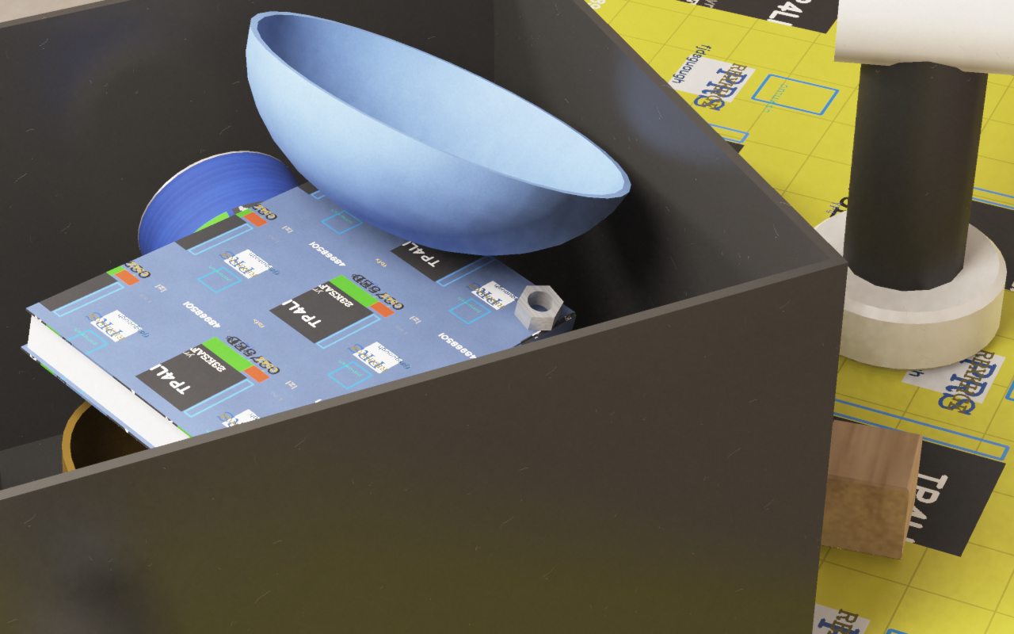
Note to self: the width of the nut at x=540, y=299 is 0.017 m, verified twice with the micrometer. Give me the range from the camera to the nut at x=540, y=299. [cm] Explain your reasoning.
Actual span = 1.7 cm (your figure)
Edge pixels: (520, 297), (557, 319)
Span in the image = √((557 - 520)² + (319 - 297)²) = 43 px
Focal length ≈ 2570 px
Depth = focal length × actual span / span in the image = 2570 × 1.7 / 43 = 101.6 cm
